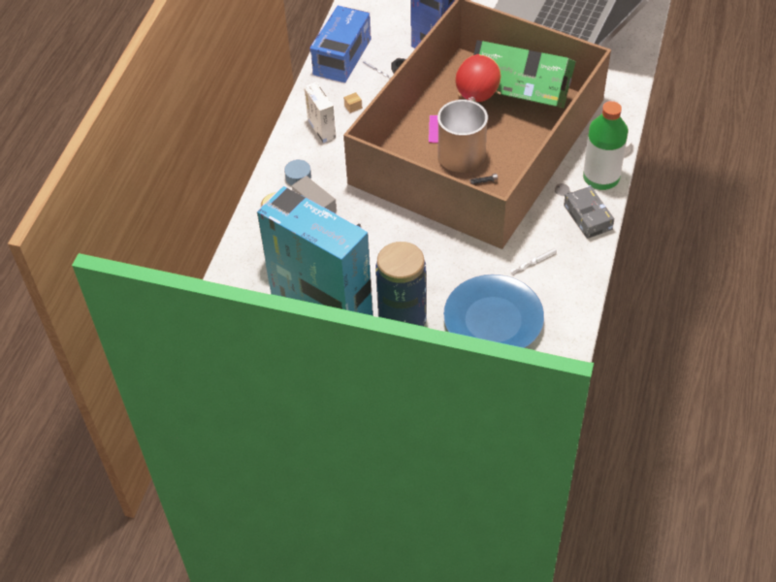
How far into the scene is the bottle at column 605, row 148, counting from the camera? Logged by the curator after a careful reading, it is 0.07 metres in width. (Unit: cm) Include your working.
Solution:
Actual span = 7.0 cm (your figure)
Edges: (587, 142), (625, 148)
Span in the image = sqrt((625 - 587)^2 + (148 - 142)^2) = 38 px
Focal length: about 1220 px
Depth = focal length * actual span / span in the image = 1220 * 7.0 / 38 = 224.7 cm
